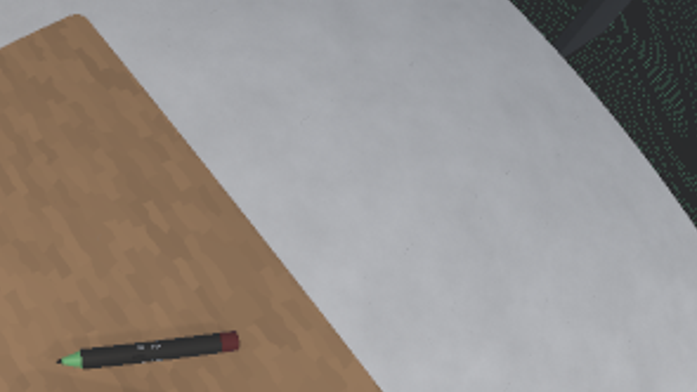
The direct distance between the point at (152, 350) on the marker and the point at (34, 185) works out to 0.178 meters.
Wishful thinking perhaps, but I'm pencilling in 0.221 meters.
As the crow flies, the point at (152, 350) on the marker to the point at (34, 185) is 0.178 meters.
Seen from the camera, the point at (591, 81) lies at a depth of 2.296 meters.
